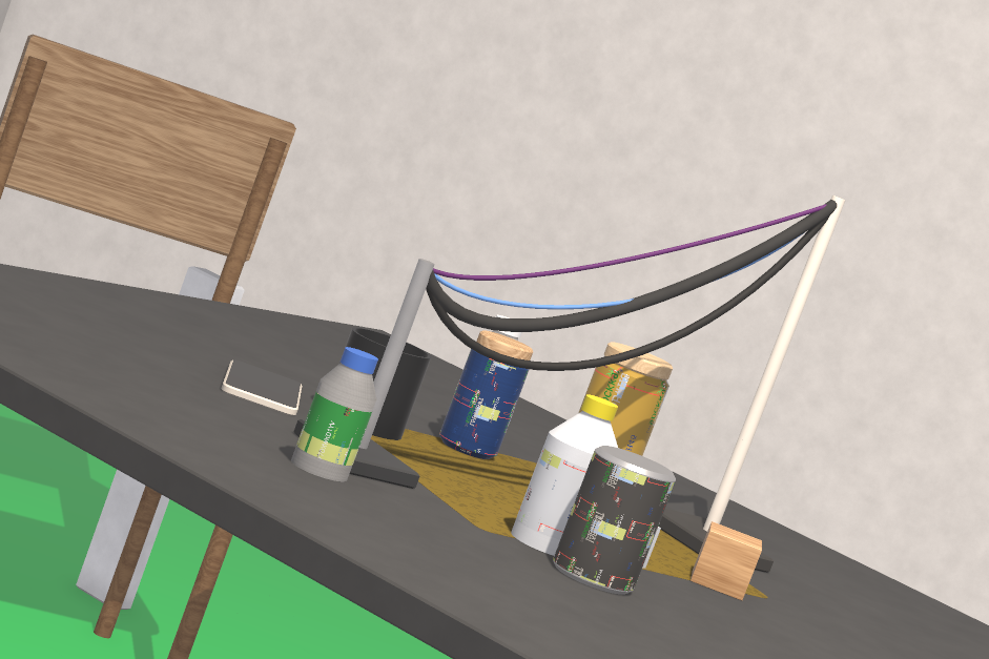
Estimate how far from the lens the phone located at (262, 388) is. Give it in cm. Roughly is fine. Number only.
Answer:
248
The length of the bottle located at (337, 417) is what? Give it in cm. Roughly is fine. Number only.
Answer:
11
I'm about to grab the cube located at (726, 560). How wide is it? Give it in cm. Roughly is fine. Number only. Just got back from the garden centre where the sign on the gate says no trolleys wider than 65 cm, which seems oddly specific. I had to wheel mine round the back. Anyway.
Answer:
5
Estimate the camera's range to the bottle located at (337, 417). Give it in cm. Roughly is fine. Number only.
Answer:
222
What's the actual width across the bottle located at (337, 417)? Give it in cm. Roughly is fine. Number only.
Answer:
5
